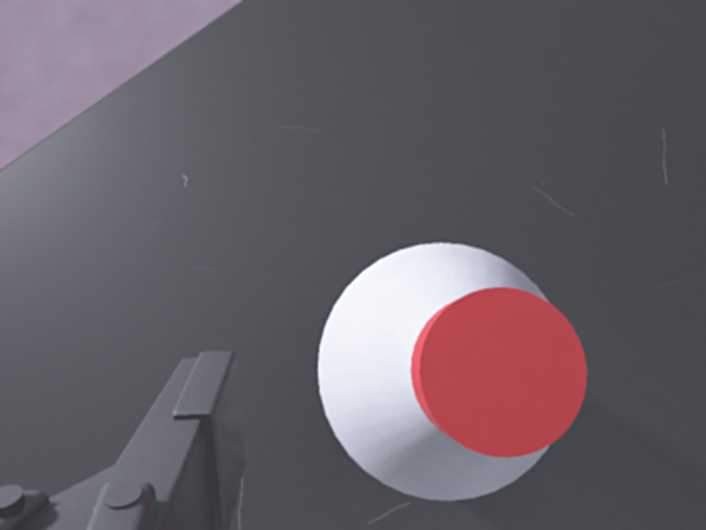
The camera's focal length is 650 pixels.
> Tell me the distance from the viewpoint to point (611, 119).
12.9 inches
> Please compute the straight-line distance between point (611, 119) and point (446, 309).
10 inches
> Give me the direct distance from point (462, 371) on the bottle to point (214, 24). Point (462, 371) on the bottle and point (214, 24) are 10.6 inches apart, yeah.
10.6 inches
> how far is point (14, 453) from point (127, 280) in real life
3.6 inches
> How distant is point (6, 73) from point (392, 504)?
27.4 inches
